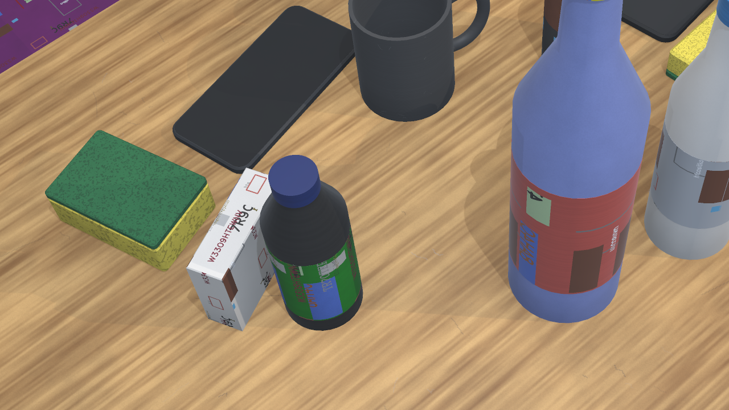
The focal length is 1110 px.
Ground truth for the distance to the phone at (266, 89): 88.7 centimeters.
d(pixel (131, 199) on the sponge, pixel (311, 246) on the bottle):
18.2 centimeters
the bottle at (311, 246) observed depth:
68.4 centimeters
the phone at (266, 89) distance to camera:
88.7 centimeters
